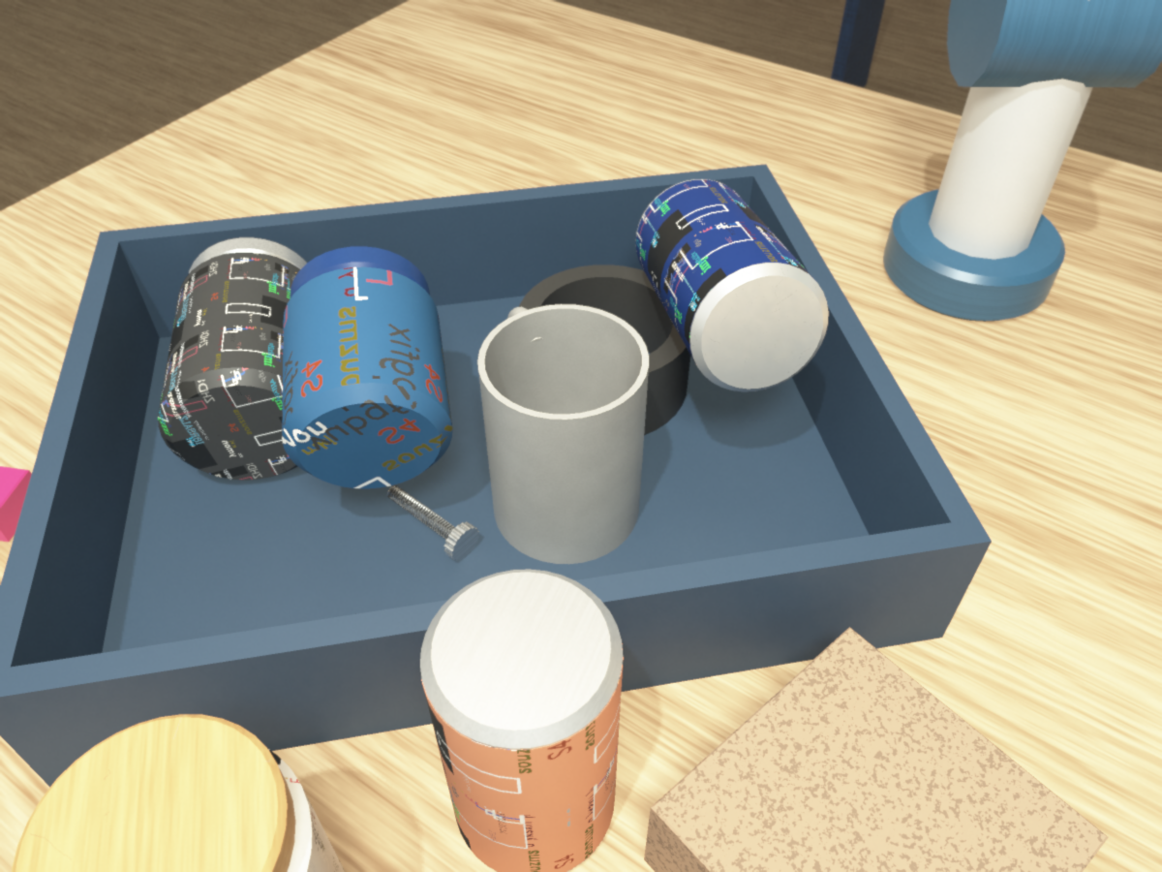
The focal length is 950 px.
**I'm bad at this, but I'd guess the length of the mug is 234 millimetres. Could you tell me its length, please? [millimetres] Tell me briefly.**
Probably 127 millimetres.

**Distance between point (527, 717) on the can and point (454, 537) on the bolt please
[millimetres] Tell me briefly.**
Around 184 millimetres.

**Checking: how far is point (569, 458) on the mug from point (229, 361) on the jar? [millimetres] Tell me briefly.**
approx 176 millimetres

